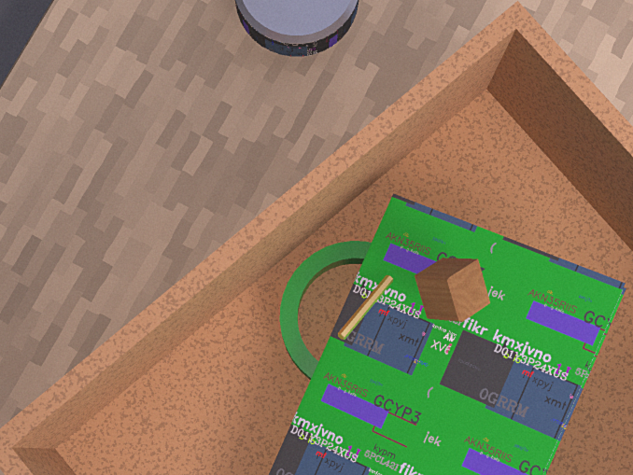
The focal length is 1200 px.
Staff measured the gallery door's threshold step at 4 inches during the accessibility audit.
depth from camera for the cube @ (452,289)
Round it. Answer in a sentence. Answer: The cube @ (452,289) is at a depth of 27 inches.
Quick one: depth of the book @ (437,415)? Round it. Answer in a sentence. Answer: The distance between the lens and the book @ (437,415) is 28 inches.
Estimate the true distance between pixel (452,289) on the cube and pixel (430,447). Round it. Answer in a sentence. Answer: The 3D distance between pixel (452,289) on the cube and pixel (430,447) comes to 4 inches.
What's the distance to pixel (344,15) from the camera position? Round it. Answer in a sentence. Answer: The range from the camera to pixel (344,15) is 31 inches.
